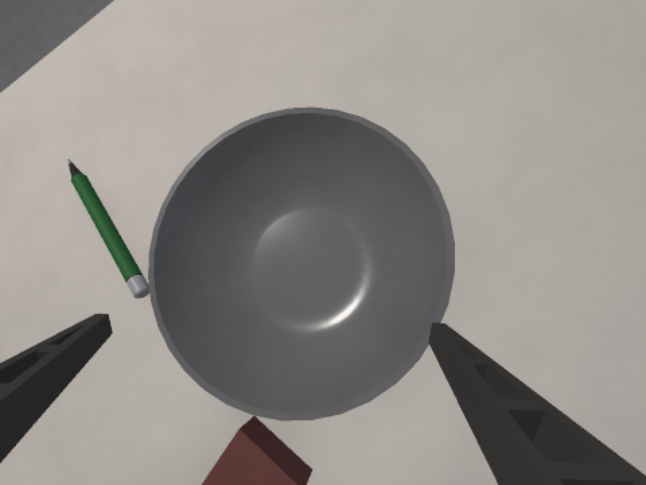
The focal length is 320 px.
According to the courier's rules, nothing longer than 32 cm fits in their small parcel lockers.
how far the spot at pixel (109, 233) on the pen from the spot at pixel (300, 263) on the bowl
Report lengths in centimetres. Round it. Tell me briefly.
The distance is about 12 cm.

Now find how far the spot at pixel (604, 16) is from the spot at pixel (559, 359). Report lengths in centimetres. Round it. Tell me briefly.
Just about 18 cm.

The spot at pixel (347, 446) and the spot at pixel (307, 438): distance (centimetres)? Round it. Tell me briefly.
2 cm

